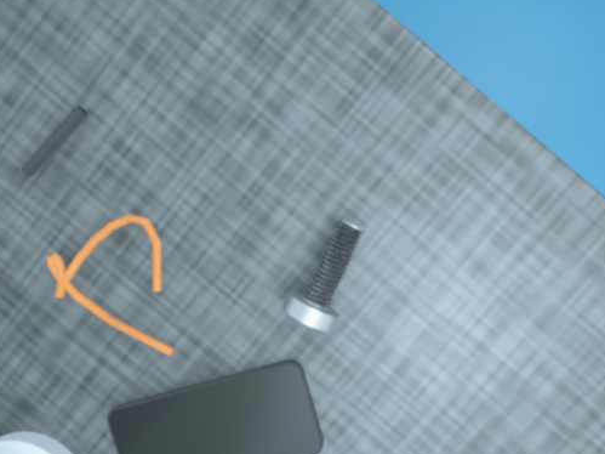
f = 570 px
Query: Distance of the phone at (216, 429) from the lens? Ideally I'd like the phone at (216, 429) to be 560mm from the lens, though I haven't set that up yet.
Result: ~405mm.
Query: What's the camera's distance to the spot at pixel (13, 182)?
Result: ~423mm.
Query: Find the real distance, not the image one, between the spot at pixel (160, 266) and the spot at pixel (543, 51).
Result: ~945mm.
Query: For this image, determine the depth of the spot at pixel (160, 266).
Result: ~410mm.
